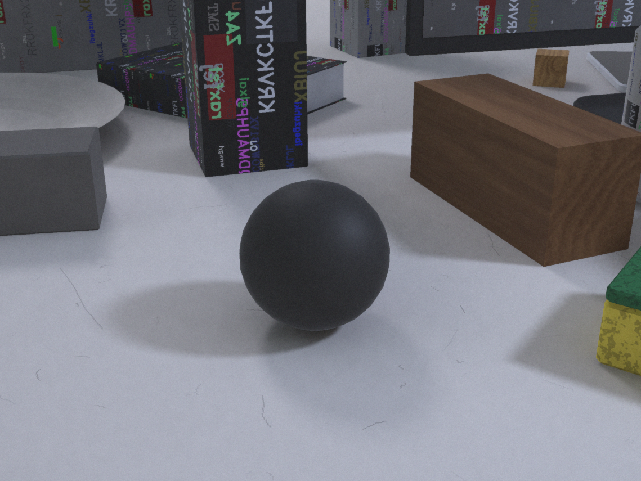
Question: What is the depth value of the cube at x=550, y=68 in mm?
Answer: 765 mm

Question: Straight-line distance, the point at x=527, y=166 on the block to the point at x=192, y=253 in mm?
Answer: 183 mm

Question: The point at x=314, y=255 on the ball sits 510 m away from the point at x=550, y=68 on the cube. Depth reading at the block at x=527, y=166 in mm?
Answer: 430 mm

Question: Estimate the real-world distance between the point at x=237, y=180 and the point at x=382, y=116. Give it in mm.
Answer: 183 mm

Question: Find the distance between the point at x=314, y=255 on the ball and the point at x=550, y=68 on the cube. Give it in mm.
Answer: Roughly 507 mm. The 510 m figure must have the wrong number or unit.

